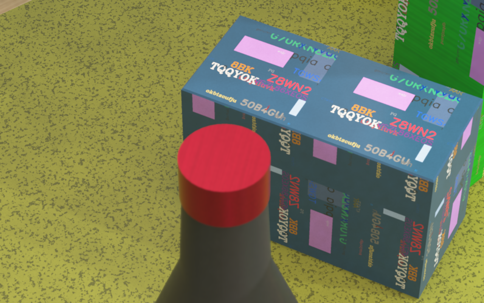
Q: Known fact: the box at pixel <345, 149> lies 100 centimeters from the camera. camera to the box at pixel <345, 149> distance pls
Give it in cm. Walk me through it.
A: Depth = 100.0 cm (your figure)
So the depth is 100.0 cm.
